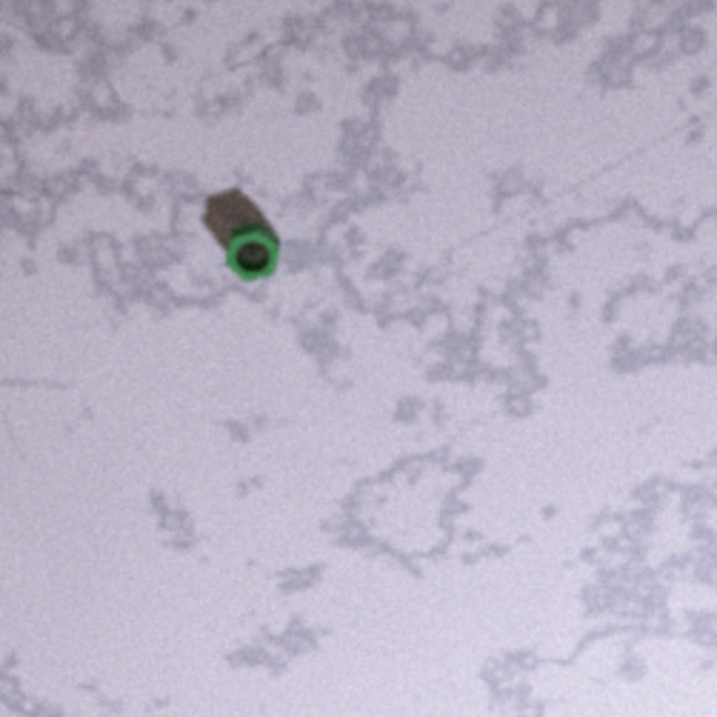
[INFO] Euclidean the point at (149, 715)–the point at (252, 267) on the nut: 0.13 metres
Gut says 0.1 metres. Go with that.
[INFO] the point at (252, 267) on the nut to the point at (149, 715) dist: 0.13 metres
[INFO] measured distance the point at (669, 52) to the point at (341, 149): 0.06 metres
